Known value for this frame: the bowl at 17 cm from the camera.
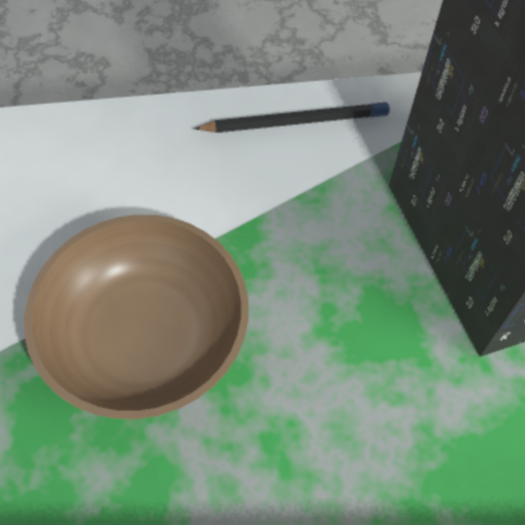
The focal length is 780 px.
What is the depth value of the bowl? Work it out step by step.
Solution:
Distance ≈ 17.0 cm (from the question)
So the depth is 17.0 cm.
